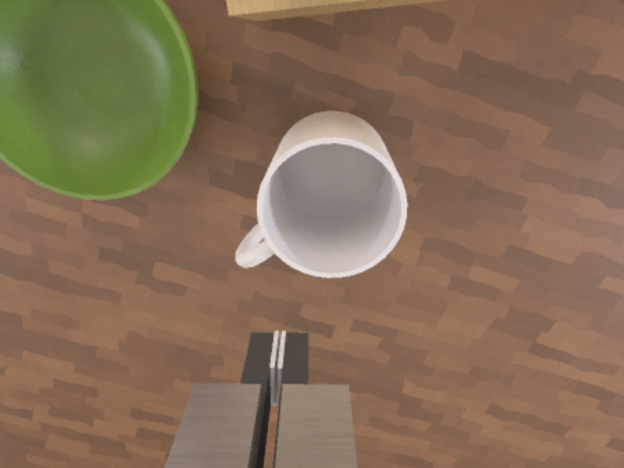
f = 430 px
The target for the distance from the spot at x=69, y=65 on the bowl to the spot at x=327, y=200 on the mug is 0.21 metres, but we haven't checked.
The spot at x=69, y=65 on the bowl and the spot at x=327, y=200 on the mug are 0.19 metres apart.
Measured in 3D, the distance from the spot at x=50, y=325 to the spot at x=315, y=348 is 0.23 metres.
